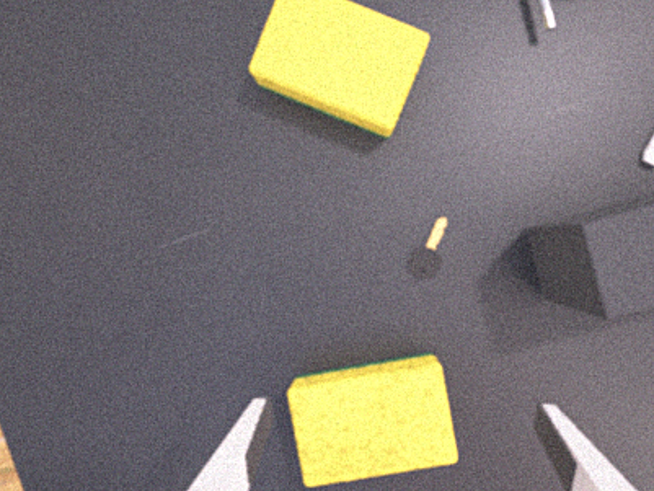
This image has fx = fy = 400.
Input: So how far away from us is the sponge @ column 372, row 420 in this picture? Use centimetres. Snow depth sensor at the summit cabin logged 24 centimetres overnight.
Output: 24.2 centimetres
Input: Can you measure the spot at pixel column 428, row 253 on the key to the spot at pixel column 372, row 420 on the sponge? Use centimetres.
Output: 11 centimetres
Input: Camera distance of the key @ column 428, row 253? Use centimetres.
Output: 26.2 centimetres
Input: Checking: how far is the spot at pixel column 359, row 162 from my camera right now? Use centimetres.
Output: 26.9 centimetres
